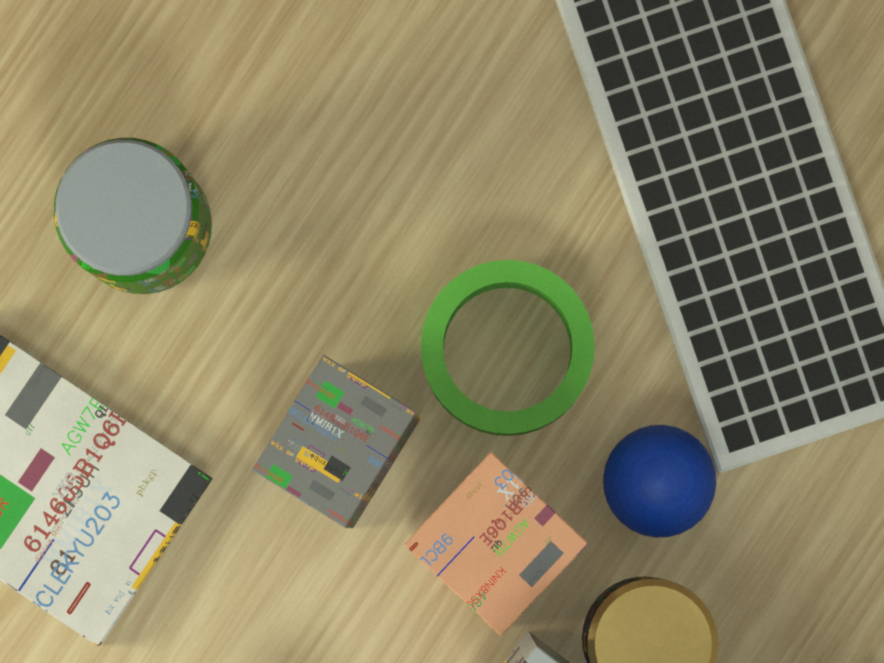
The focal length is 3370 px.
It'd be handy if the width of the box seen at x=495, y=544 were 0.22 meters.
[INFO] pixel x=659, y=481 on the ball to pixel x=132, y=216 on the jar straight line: 0.34 meters
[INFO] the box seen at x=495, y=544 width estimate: 0.07 meters
